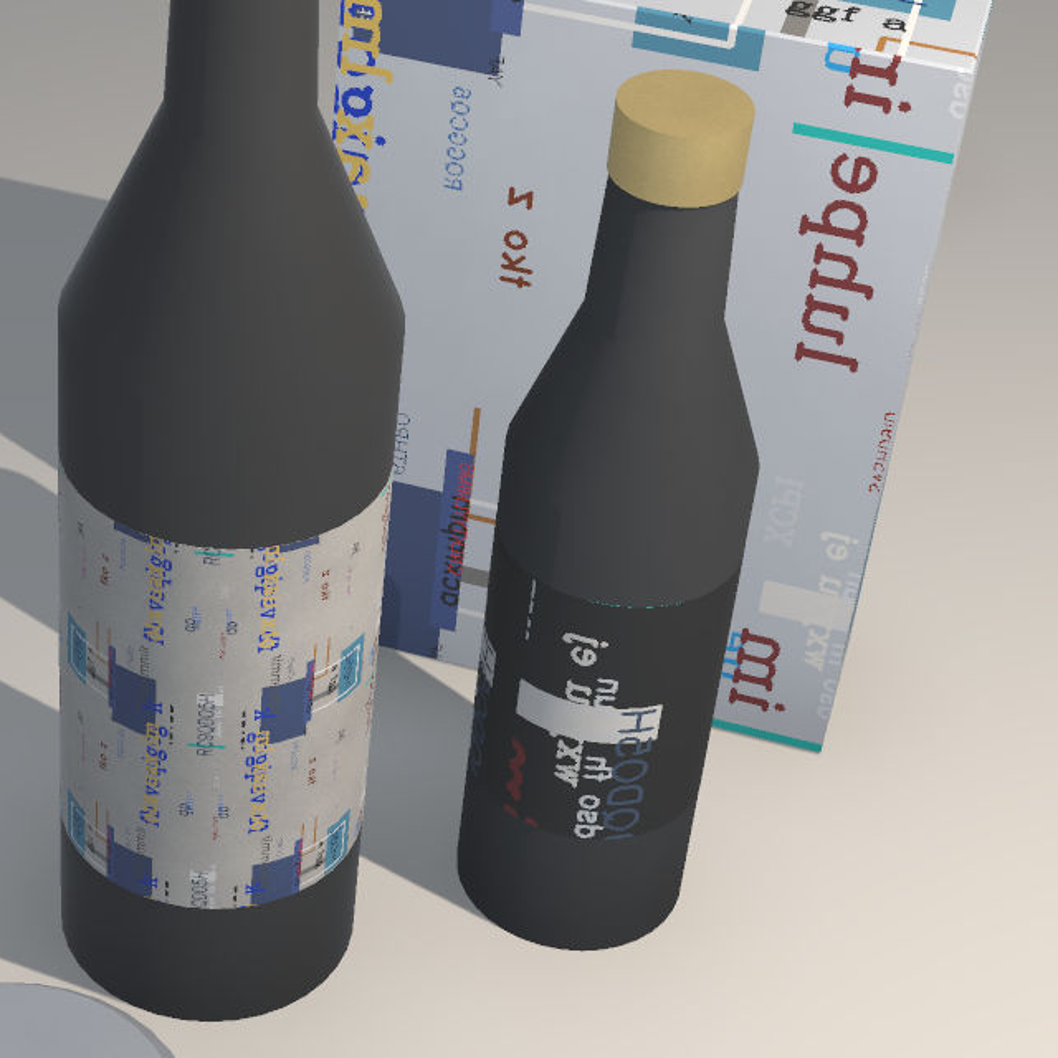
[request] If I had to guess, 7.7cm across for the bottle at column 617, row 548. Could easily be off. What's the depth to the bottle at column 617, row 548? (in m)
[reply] Roughly 0.631 m from the viewpoint.
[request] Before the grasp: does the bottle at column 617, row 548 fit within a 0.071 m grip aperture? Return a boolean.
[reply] true
